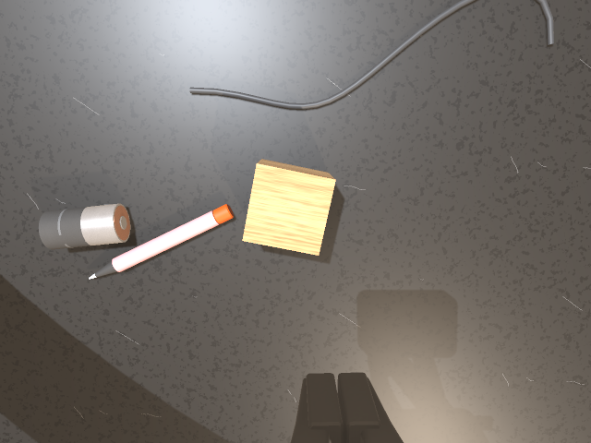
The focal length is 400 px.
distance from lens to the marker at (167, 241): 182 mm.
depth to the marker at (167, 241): 182 mm
